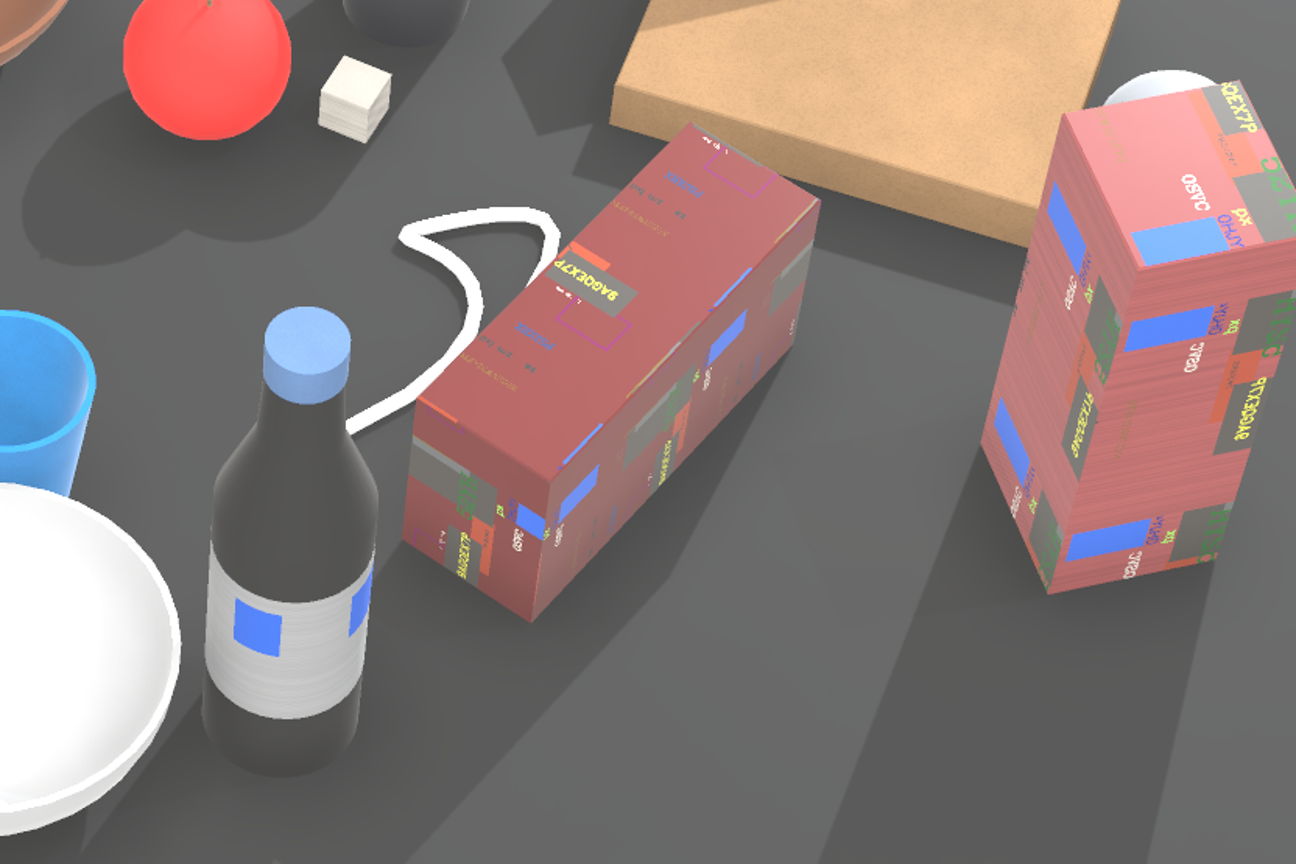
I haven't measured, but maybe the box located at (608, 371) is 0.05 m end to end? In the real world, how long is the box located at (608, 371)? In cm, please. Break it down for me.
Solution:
Distance ~ 201.2 cm
Opposite edges: (430, 556), (784, 180)
Span in pixels = sqrt((784 - 430)**2 + (556 - 180)**2) = 516 px
Focal length ~ 5150 px
Actual span = distance * span in pixels / focal length = 201.2 * 516 / 5150 = 20.2 cm
